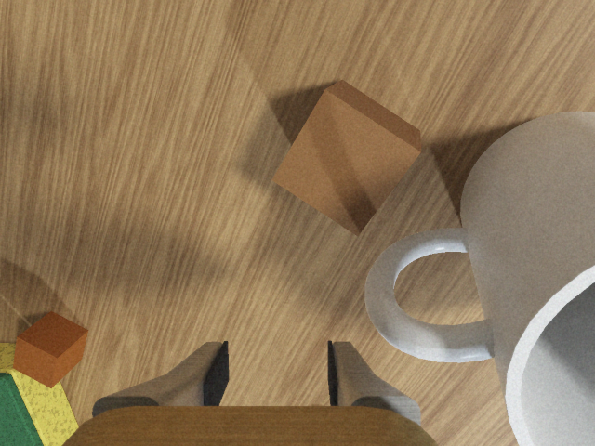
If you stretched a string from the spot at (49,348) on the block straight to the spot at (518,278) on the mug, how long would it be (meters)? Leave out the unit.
0.265
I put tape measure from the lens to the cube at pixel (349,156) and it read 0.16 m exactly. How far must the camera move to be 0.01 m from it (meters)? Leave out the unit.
0.15
